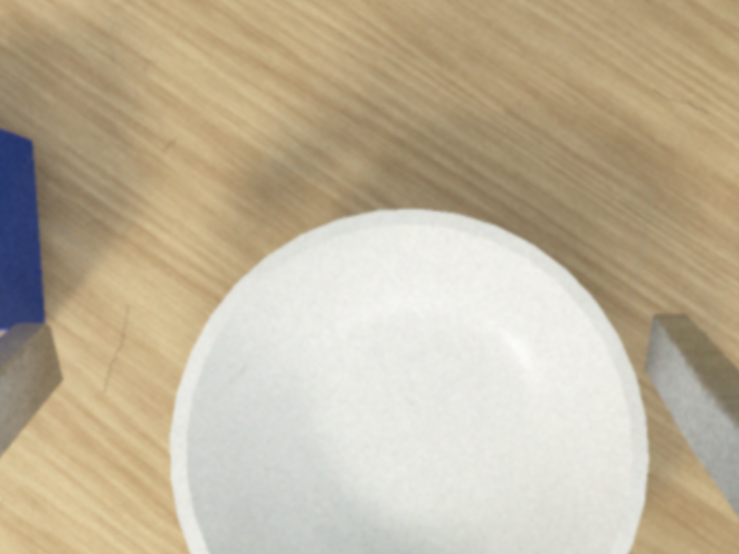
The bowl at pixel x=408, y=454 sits 0.148 m from the camera.
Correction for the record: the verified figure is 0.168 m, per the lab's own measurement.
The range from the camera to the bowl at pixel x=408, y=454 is 0.168 m.
